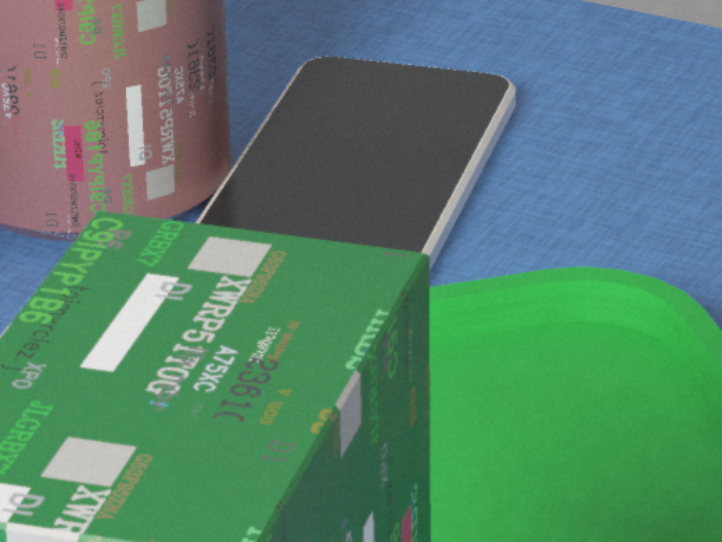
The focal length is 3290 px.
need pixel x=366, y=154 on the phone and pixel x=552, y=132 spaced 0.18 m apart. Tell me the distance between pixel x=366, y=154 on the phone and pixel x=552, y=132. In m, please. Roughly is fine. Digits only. 0.06
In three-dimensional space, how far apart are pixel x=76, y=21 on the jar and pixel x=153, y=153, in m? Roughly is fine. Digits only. 0.05
